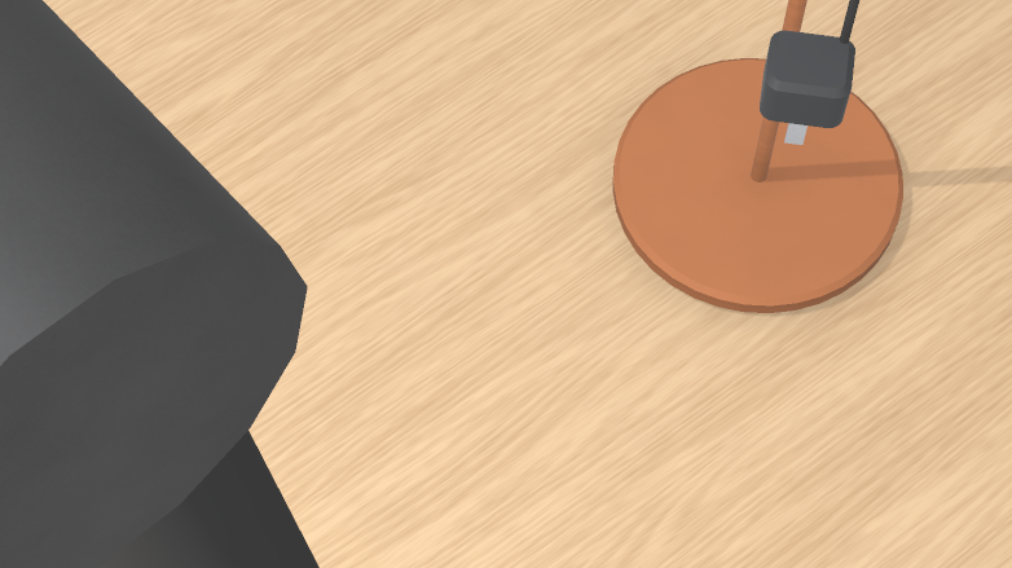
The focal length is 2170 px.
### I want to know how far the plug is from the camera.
approximately 709 mm

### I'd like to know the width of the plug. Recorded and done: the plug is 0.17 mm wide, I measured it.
That 0.17 mm doesn't fit this picture. I'd estimate 28 mm.

